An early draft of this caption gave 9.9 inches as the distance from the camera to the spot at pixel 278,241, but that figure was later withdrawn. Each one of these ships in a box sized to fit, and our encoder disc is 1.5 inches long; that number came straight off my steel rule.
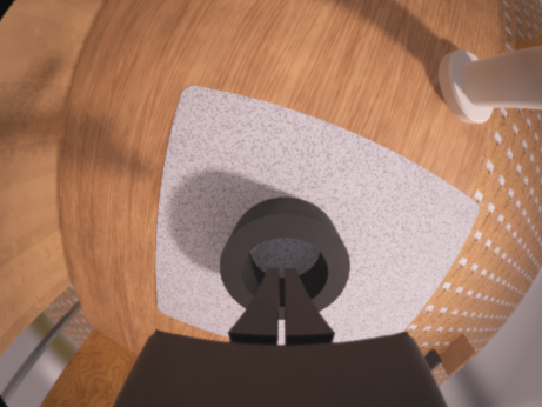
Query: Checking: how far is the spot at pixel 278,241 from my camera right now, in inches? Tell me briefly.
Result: Approximately 8.5 inches.
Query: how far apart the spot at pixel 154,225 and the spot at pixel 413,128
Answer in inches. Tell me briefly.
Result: Estimated: 12.1 inches.
